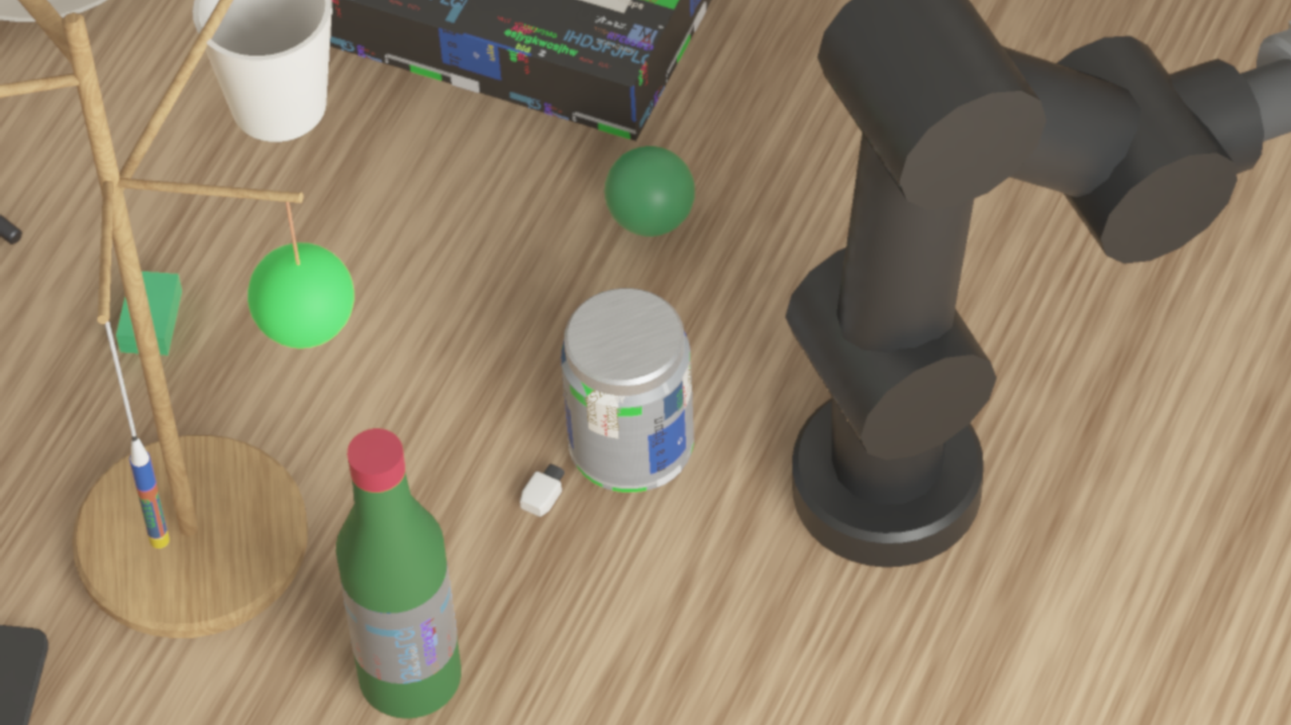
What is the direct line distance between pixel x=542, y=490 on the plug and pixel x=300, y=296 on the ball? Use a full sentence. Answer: In the real scene, pixel x=542, y=490 on the plug and pixel x=300, y=296 on the ball are separated by 1ft, point to point.
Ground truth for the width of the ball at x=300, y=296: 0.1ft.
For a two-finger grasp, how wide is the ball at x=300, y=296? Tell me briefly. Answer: Width-wise, the ball at x=300, y=296 comes in at 0.1ft.
